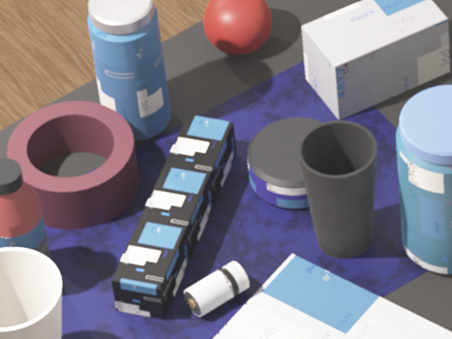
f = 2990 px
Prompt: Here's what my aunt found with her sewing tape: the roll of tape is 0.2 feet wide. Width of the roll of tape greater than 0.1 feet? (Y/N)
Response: Y.

